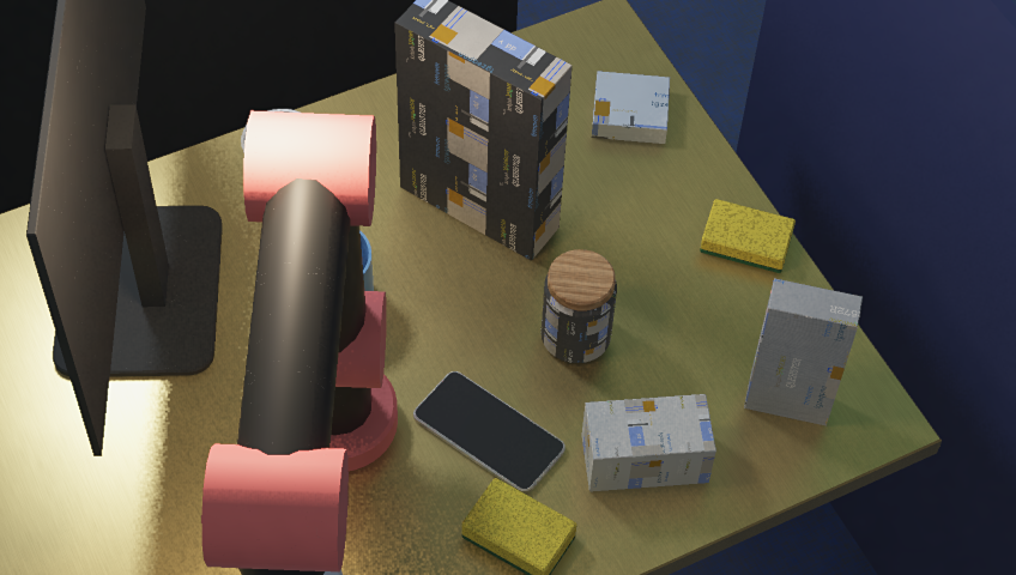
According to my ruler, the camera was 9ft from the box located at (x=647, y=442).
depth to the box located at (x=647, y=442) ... 9ft
